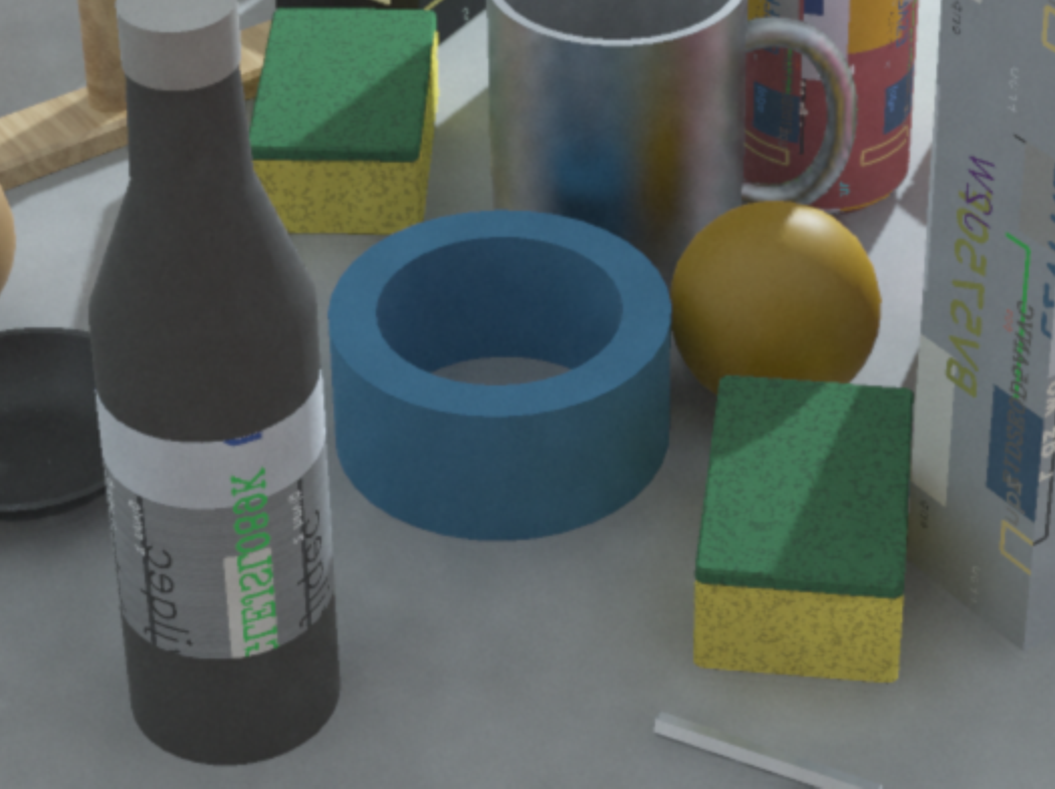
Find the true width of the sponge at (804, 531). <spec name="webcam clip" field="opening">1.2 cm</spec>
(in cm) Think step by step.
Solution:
Depth ≈ 92.6 cm
Opposite edges: (702, 522), (905, 535)
Span in the image = √((905 − 702)² + (535 − 522)²) = 203 px
Focal length ≈ 3260 px
True span = depth × span in the image ÷ focal length = 92.6 × 203 ÷ 3260 = 5.8 cm
